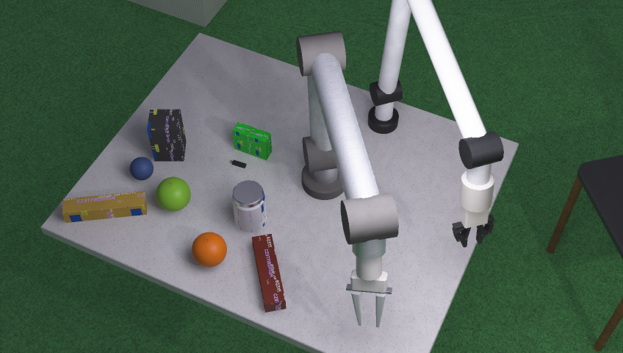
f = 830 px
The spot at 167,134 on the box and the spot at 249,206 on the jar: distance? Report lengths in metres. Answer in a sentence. Measured in 3D, the distance from the spot at 167,134 on the box to the spot at 249,206 on the jar is 0.29 m.
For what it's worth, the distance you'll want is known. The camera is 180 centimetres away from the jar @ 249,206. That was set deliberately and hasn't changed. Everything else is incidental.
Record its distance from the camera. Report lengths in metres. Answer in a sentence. The camera sees the jar @ 249,206 at a depth of 1.8 m.
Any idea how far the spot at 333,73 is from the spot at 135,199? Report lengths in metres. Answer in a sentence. From the spot at 333,73 to the spot at 135,199 it is 0.57 m.
